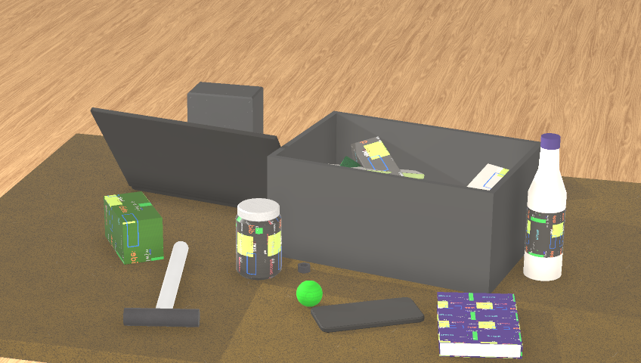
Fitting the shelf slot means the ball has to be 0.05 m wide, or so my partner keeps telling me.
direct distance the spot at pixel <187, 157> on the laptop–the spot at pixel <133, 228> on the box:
0.22 m
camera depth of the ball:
2.38 m
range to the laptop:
2.71 m
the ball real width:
0.04 m
